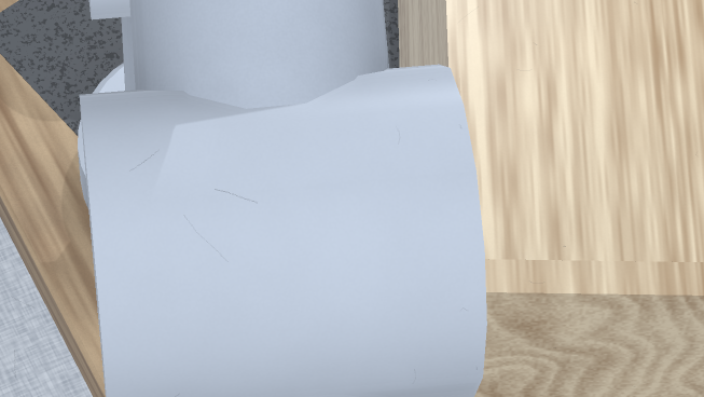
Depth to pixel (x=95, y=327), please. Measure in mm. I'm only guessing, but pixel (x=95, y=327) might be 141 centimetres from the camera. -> It's about 1105 millimetres away.
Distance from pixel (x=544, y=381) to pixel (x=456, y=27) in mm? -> About 133 millimetres.
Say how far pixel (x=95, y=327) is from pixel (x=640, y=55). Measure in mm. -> ~309 millimetres
